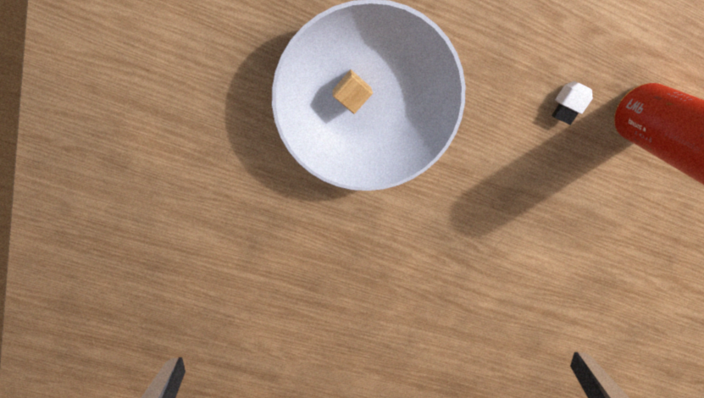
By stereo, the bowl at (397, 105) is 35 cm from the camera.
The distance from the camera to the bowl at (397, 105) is 35 cm.
